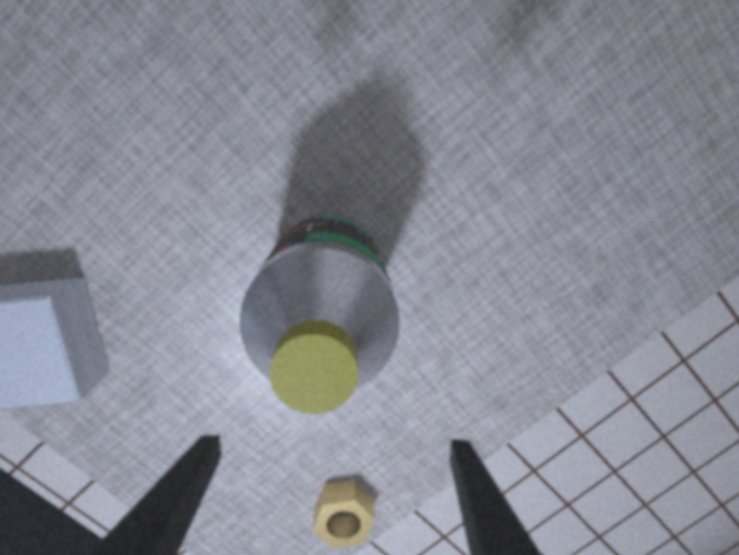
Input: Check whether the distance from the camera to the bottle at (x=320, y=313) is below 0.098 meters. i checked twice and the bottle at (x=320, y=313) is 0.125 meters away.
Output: Nope
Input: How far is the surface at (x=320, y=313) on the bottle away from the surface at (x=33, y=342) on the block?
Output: Around 0.142 meters
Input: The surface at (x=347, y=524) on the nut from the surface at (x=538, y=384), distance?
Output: Around 0.128 meters
